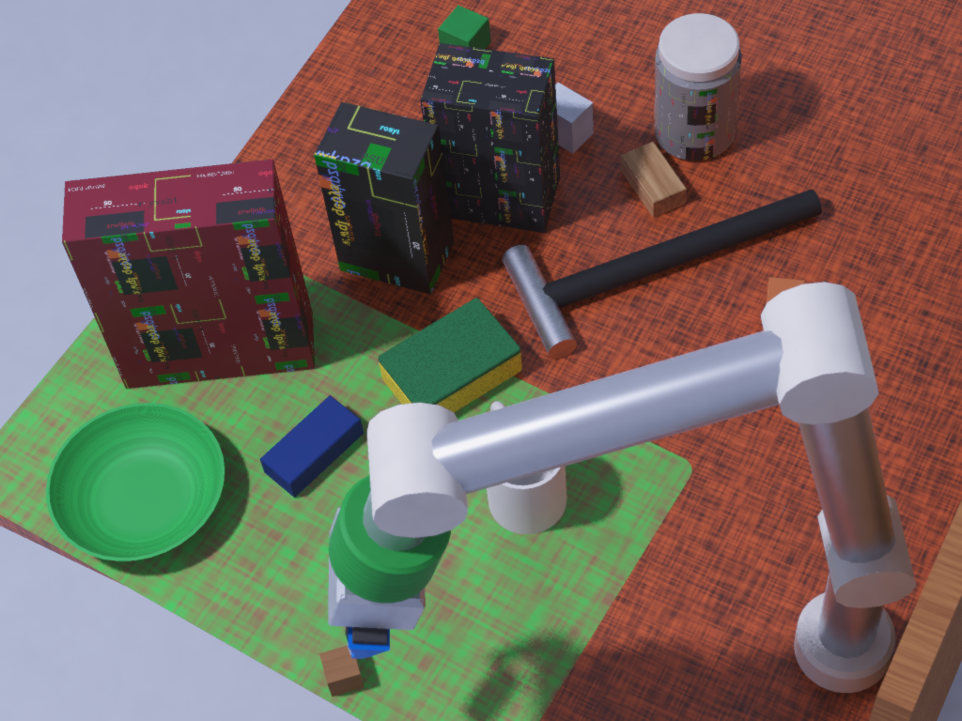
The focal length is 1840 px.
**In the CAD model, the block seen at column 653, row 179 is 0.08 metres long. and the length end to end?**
0.08 metres, going by the figure you gave.

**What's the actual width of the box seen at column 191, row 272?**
0.21 metres wide.

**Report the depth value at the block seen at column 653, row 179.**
2 metres.

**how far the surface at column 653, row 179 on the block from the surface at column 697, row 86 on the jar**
It comes to 0.12 metres.

